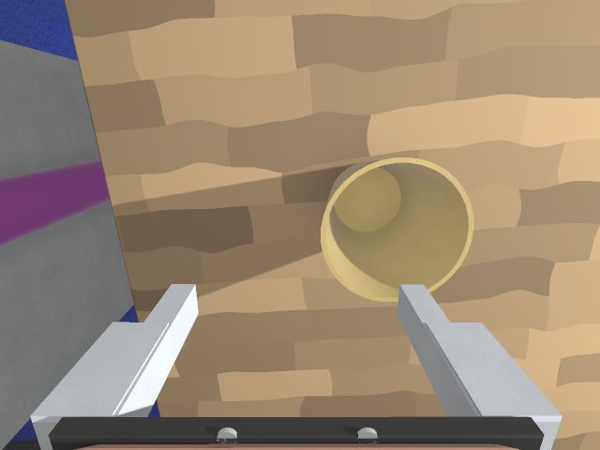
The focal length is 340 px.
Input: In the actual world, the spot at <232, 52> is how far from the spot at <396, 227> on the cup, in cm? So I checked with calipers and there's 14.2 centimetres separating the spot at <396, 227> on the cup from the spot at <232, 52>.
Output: 14.2 centimetres
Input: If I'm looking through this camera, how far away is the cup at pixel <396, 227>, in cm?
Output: 21.2 centimetres
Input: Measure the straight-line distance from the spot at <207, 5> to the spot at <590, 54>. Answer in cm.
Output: 21.9 centimetres
